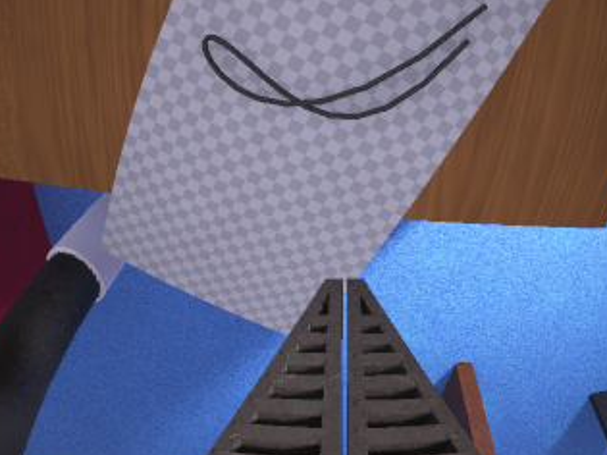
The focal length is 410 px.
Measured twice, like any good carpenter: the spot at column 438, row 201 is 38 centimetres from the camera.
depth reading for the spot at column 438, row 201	38 centimetres.
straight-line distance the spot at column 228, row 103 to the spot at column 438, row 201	22 centimetres.
